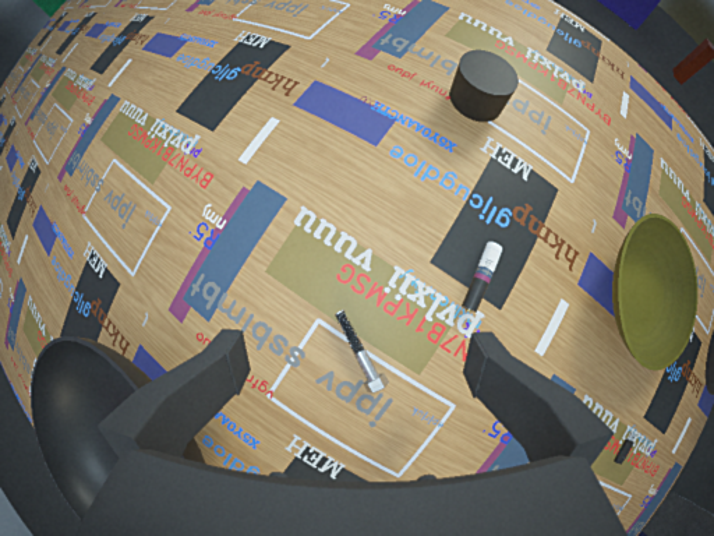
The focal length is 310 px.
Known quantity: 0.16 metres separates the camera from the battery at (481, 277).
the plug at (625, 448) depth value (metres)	0.142
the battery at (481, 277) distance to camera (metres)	0.16
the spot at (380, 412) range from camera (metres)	0.164
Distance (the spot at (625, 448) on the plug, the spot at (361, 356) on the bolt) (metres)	0.227
